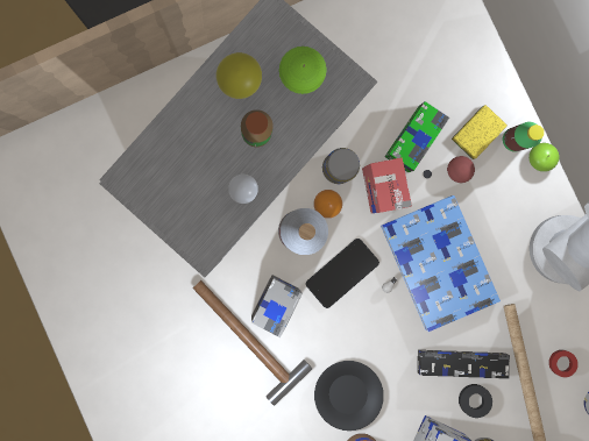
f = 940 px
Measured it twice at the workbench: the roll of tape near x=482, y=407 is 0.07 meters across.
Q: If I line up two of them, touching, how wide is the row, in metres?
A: 0.14
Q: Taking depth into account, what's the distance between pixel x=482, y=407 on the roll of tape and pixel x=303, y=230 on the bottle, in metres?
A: 0.63
